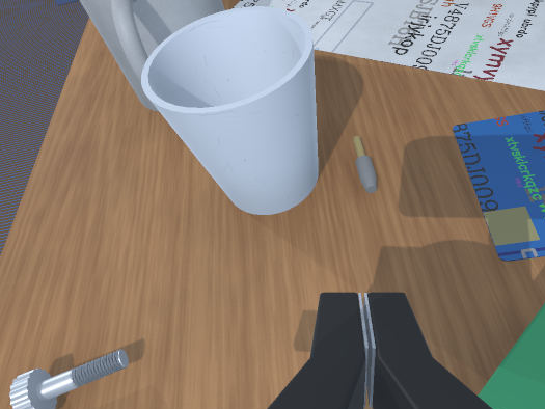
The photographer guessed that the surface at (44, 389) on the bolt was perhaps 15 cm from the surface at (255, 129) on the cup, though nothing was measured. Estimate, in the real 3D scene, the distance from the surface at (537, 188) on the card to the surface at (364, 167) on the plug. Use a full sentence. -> The vector from the surface at (537, 188) on the card to the surface at (364, 167) on the plug has a length of 8.1 cm.
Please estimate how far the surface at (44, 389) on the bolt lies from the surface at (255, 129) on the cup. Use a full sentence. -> The segment joining the surface at (44, 389) on the bolt and the surface at (255, 129) on the cup has a length of 13.2 cm.
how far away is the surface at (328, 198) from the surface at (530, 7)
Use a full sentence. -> Measured point to point, the surface at (530, 7) and the surface at (328, 198) are 20 cm apart.
